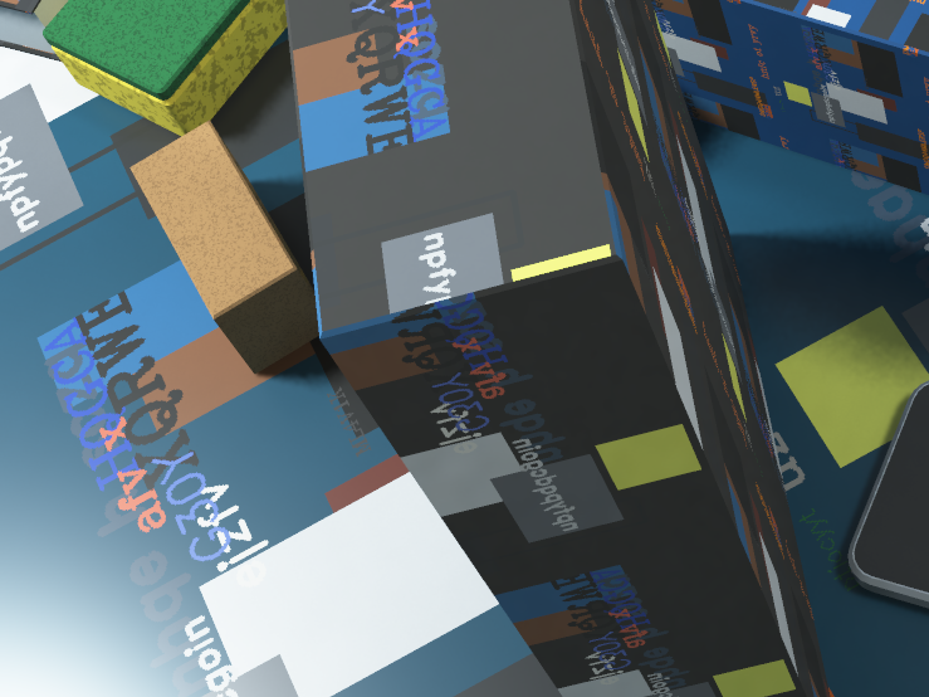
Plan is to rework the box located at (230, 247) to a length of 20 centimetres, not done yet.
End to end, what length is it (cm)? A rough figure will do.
8 centimetres
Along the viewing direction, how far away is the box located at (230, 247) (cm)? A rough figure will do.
70 centimetres
